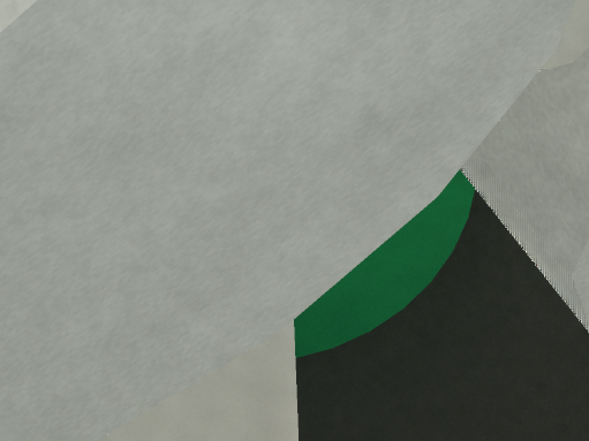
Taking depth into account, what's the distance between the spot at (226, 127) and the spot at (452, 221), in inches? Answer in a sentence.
The distance is about 16.5 inches.
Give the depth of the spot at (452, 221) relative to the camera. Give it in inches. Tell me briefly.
Somewhere near 34.9 inches.
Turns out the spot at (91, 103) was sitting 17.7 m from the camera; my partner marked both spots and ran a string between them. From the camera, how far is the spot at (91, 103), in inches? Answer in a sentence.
Roughly 17.7 inches. The 17.7 m figure must have the wrong number or unit.
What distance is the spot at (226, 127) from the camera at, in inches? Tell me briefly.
Roughly 18.4 inches.
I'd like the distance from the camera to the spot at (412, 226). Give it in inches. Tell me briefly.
Roughly 34.1 inches.
